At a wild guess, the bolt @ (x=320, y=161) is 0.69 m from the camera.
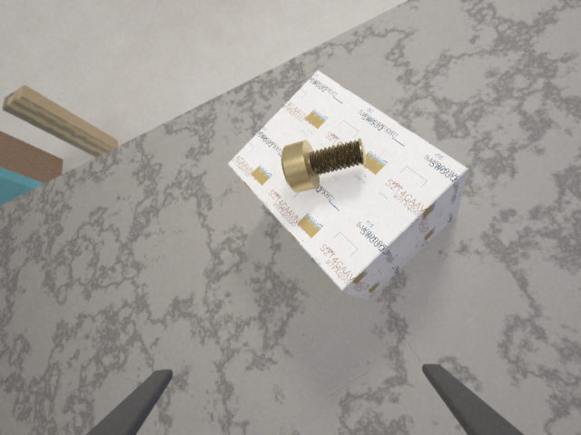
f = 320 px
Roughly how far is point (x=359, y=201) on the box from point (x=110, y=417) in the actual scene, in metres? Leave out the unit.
0.153
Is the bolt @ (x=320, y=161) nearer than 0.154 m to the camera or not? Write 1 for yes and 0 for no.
0
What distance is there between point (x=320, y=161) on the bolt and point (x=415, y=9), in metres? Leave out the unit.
0.244
